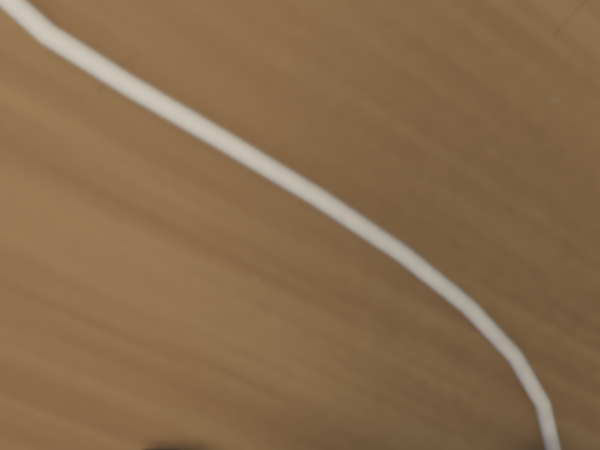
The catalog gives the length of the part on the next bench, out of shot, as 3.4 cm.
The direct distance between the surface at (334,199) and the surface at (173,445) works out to 6 cm.
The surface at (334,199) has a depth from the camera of 10 cm.
